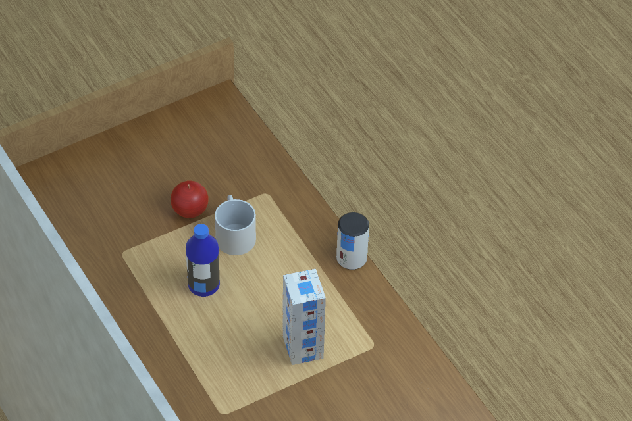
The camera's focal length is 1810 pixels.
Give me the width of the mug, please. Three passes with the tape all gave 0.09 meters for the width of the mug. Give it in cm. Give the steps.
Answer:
Actual span = 9.0 cm (as stated)
So the width is 9.0 cm.
